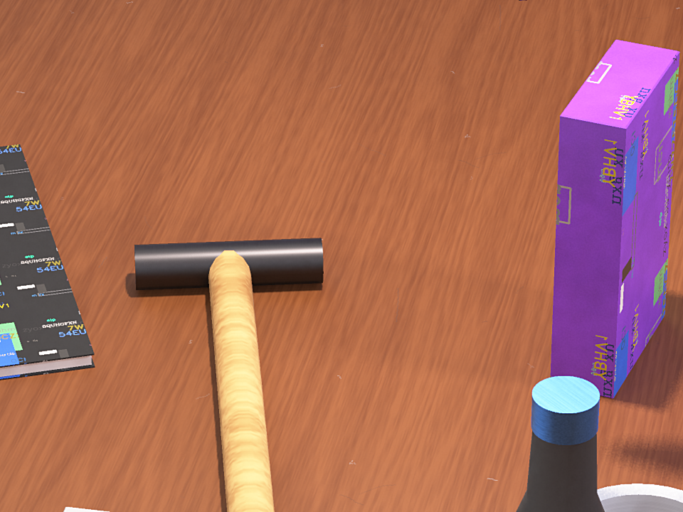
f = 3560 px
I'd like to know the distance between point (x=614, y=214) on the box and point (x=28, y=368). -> It's about 35cm.
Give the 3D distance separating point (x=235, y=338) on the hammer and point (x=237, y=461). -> About 12cm, straight-line.
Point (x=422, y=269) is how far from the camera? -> Estimated at 212cm.
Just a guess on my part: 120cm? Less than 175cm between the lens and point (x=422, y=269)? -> No
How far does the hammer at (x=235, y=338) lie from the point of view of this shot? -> Somewhere near 200cm.
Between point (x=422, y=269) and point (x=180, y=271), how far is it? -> Somewhere around 15cm.
